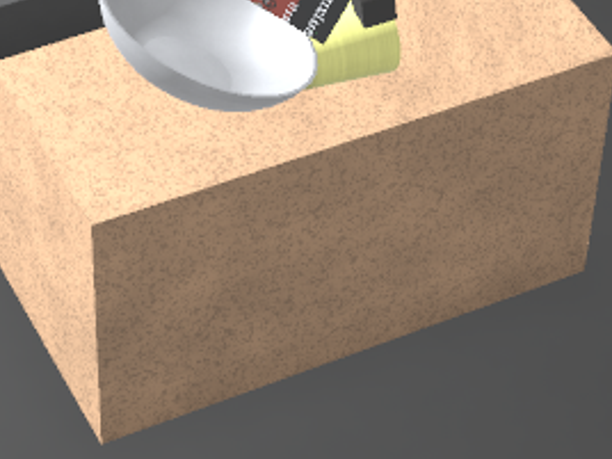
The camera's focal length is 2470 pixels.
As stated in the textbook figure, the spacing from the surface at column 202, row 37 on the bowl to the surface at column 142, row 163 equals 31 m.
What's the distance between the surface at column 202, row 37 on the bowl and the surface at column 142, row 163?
Roughly 0.11 m. The 31 m figure must have the wrong number or unit.
